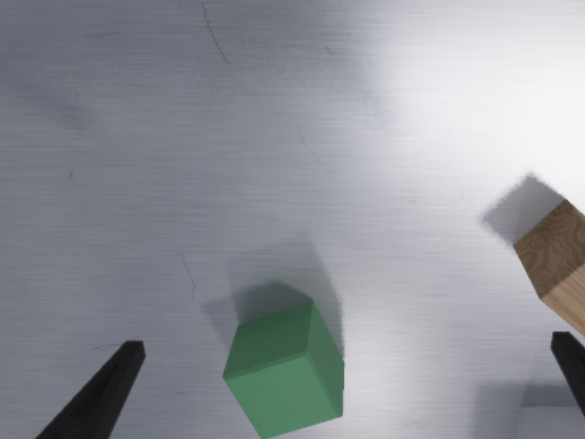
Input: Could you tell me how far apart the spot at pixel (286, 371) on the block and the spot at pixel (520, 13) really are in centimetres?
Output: That's roughly 16.2 centimetres.
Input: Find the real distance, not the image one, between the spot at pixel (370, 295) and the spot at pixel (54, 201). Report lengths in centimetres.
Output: It's about 14 centimetres.
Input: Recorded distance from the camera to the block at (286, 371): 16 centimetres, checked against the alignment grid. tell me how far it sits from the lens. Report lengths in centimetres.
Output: That's 16 centimetres.
